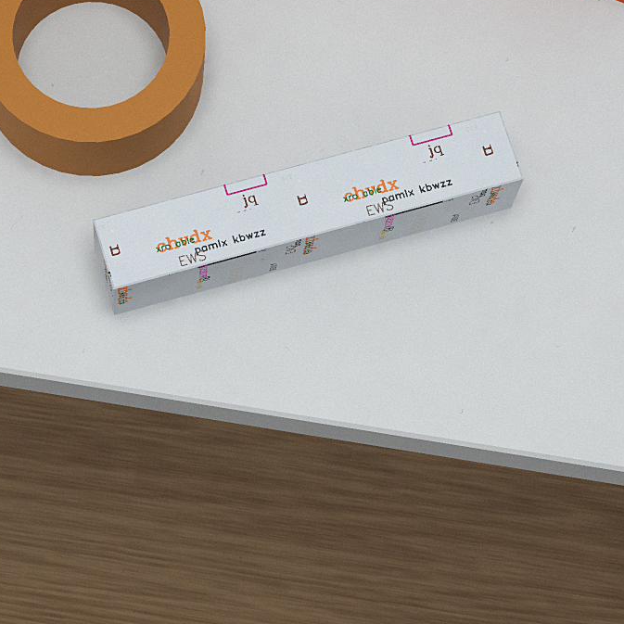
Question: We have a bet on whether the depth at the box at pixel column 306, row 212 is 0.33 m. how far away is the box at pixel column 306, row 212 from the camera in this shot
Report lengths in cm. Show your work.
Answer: Physical size ≈ 20.5 cm
Opposite edges: (100, 268), (515, 156)
Apparent size = √((515 − 100)² + (268 − 156)²) = 430 px
Focal length ≈ 2570 px
Depth = focal length × physical size ÷ apparent size = 2570 × 20.5 ÷ 430 = 122.5 cm
